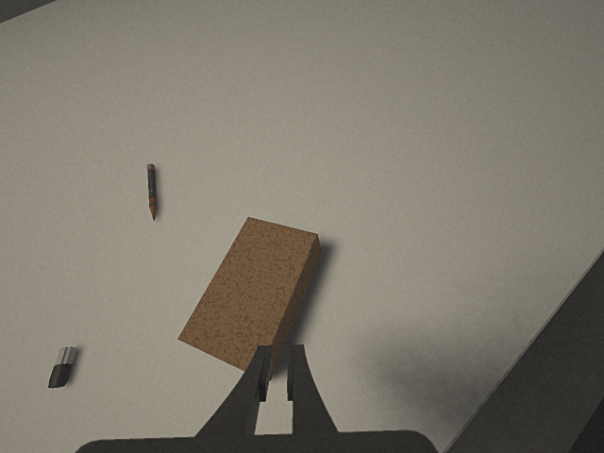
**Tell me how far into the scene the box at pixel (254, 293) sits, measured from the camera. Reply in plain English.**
226 mm or so.

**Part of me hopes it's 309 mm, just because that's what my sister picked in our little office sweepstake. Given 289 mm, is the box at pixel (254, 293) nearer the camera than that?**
yes

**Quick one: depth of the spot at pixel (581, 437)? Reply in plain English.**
Its depth is about 651 mm.

